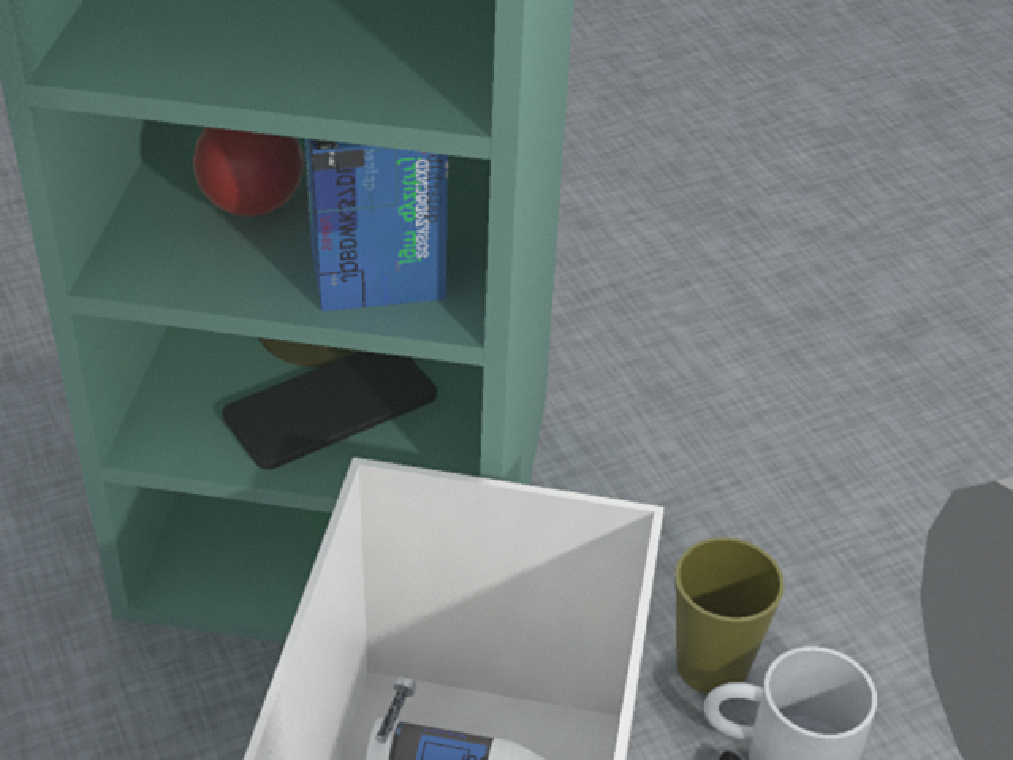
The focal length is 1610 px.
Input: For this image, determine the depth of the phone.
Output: around 1130 millimetres
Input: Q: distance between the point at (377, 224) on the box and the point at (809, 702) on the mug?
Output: around 477 millimetres
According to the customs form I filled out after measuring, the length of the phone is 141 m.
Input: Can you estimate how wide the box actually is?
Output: around 80 millimetres
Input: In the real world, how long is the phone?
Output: It looks closer to 141 millimetres, so I'd double-check that 141 m.
